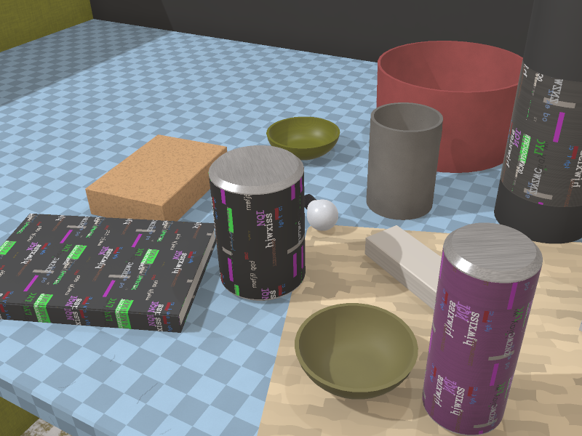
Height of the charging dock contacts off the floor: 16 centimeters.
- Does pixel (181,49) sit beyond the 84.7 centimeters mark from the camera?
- yes
